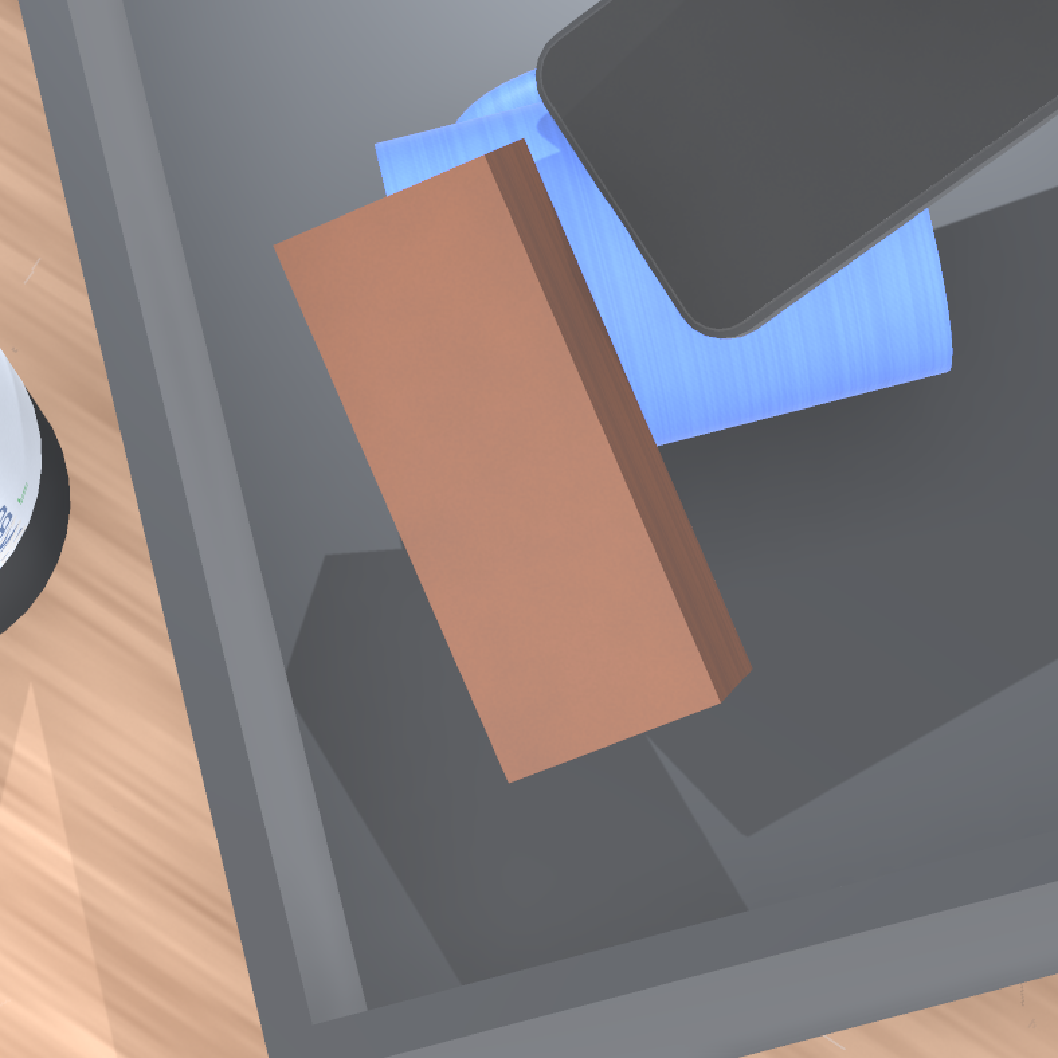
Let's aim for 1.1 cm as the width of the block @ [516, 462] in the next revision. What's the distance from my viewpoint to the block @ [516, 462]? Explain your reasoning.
True size: about 5.5 cm
Opposite edges: (393, 518), (641, 411)
Apparent size = sqrt((641 - 393)^2 + (518 - 411)^2) = 270 px
Focal length: about 4170 px
Distance = focal length * true size / apparent size = 4170 * 5.5 / 270 = 84.9 cm
